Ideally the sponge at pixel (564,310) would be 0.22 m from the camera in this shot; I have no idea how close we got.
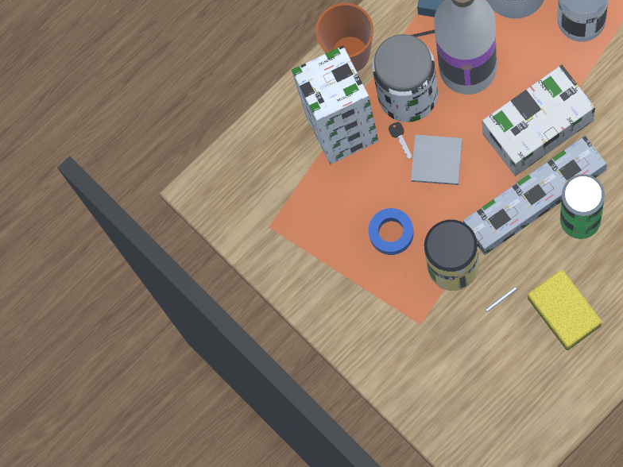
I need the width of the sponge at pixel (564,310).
Around 0.06 m, I'd say.

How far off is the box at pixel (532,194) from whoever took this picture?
Its depth is about 2.94 m.

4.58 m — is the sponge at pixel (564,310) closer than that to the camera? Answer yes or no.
Yes.

